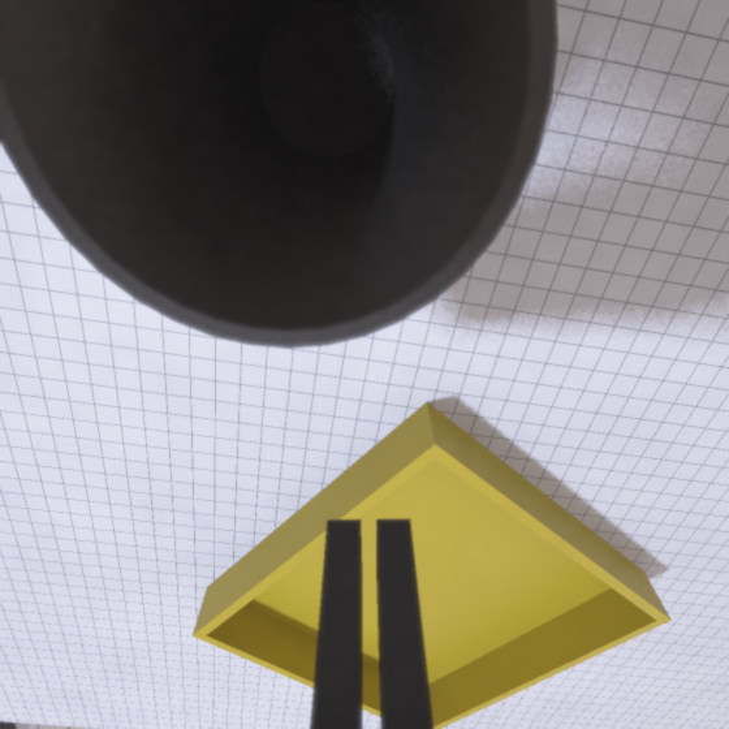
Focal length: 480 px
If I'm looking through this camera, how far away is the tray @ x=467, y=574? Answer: ~0.275 metres.
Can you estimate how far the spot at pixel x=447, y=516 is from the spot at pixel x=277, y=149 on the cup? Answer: ~0.192 metres.
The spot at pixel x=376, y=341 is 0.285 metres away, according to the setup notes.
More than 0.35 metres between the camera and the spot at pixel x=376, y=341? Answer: Nope.
